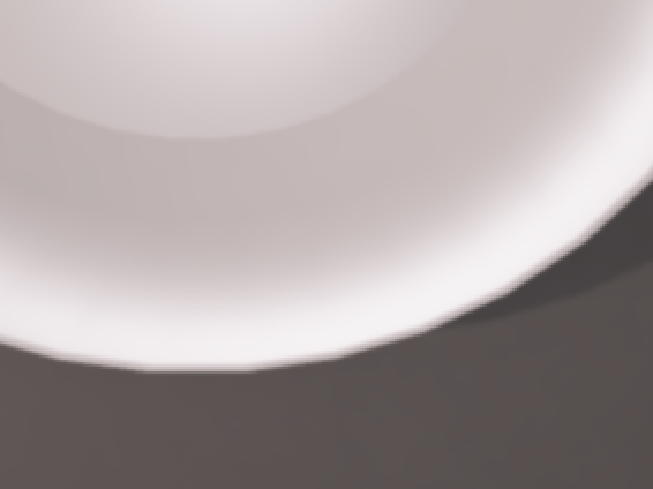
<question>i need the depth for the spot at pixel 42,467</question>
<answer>446 millimetres</answer>
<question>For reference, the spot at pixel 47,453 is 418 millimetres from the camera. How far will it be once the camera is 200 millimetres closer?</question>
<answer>218 millimetres</answer>
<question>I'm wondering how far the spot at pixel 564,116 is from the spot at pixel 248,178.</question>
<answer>74 millimetres</answer>
